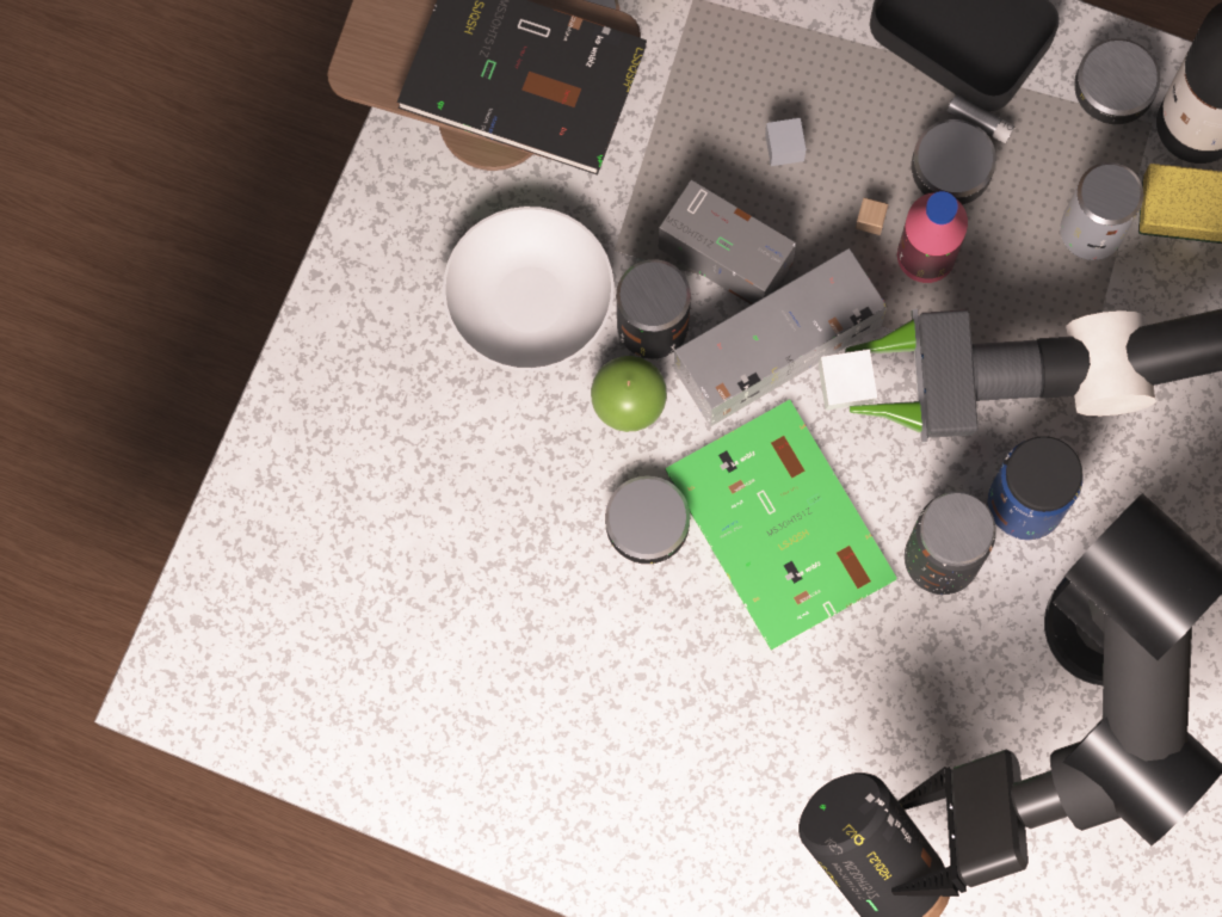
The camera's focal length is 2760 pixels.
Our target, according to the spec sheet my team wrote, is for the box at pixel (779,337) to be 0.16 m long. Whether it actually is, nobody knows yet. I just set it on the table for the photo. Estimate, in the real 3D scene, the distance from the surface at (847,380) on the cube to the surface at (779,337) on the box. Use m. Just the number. 0.11
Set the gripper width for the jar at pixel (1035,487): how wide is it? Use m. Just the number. 0.08
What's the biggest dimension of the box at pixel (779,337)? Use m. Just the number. 0.21
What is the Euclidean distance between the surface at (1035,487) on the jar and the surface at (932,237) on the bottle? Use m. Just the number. 0.27
